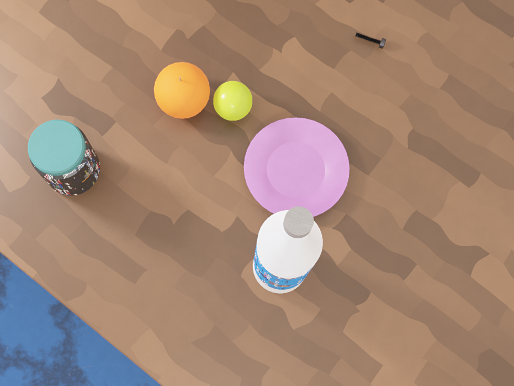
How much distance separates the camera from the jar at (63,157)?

Roughly 97.4 cm from the viewpoint.

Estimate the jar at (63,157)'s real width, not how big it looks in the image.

8 cm or so.

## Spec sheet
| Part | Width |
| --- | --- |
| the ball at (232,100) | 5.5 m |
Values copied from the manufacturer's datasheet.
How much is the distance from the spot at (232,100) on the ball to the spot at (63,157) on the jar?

Approximately 25 cm.

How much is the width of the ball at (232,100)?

It looks closer to 5.5 cm, so I'd double-check that 5.5 m.

